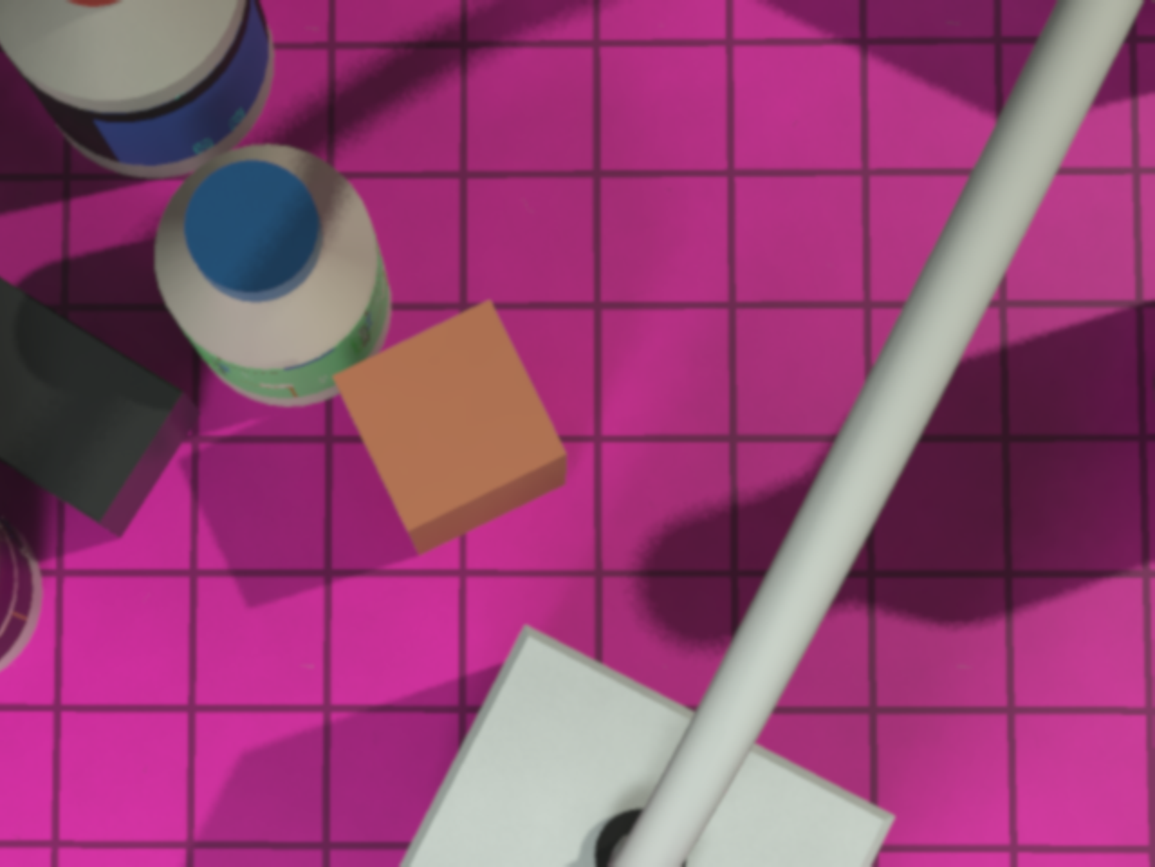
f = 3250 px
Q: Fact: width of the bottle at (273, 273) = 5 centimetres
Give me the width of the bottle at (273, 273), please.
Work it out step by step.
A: True size = 5.0 cm (as stated)
There's nothing to calculate: the width is 5.0 cm.
